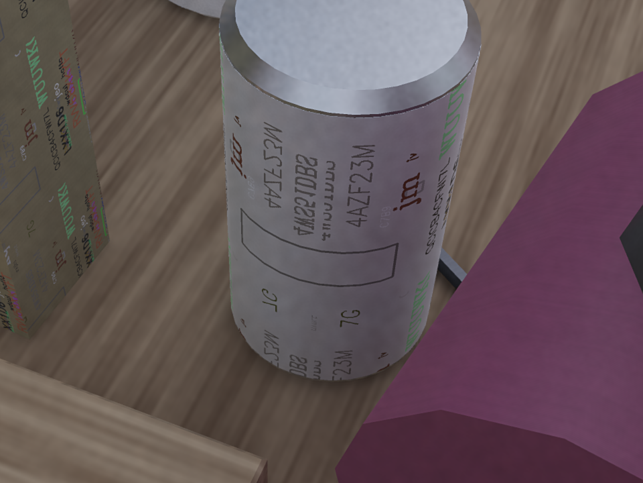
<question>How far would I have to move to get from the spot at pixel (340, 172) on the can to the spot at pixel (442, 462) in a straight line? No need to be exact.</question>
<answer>10 centimeters</answer>
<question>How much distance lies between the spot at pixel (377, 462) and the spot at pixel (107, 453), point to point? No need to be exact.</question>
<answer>12 centimeters</answer>
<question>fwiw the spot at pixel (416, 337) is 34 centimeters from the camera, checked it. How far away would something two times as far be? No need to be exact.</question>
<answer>68 centimeters</answer>
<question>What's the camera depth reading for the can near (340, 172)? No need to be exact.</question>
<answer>26 centimeters</answer>
